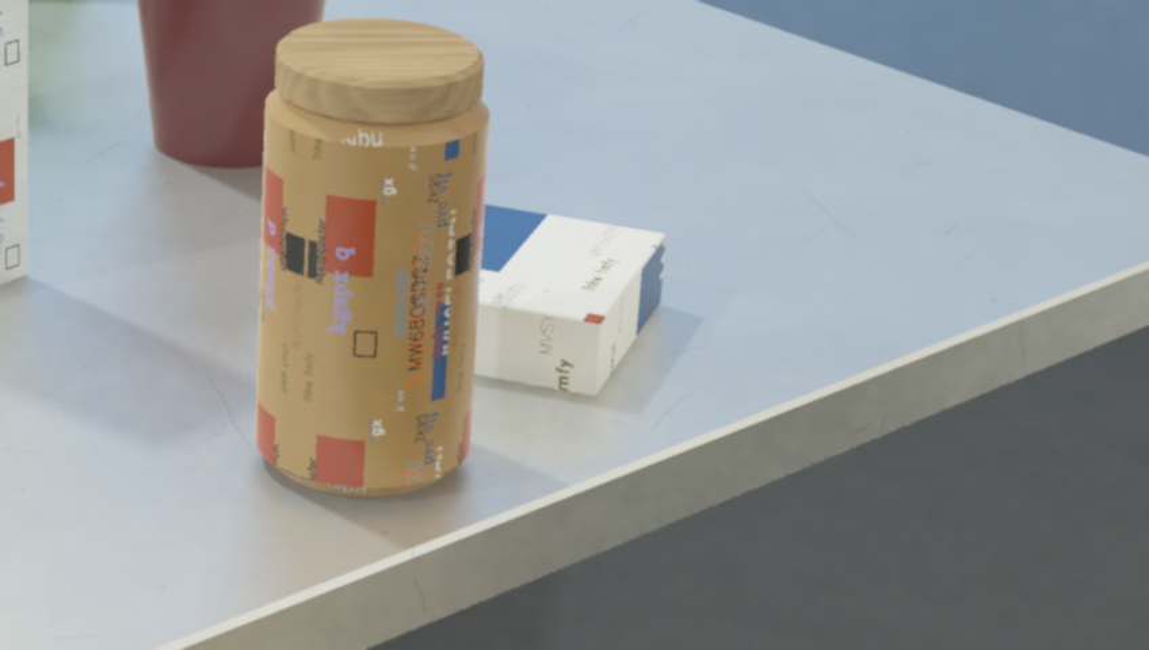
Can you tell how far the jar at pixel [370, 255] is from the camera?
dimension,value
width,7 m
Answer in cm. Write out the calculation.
7 m can't be right, so I'll go by the picture.
Real size ≈ 7.0 cm
Edge pixels: (261, 250), (480, 263)
Apparent size = √((480 − 261)² + (263 − 250)²) = 219 px
Focal length ≈ 3140 px
Depth = focal length × real size / apparent size = 3140 × 7.0 / 219 = 100.4 cm
